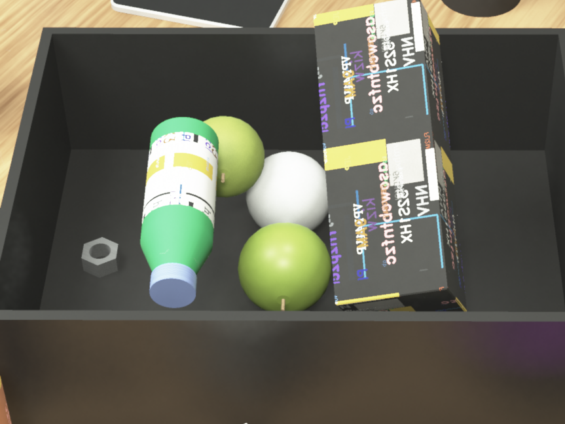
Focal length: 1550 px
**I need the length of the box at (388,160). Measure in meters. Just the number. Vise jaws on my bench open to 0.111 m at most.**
0.207

